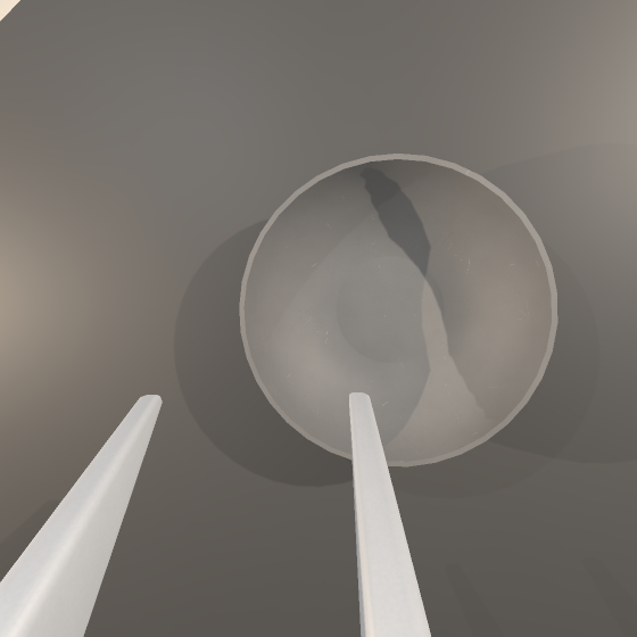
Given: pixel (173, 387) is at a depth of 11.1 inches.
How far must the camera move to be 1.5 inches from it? 9.6 inches
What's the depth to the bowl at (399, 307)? 9.8 inches
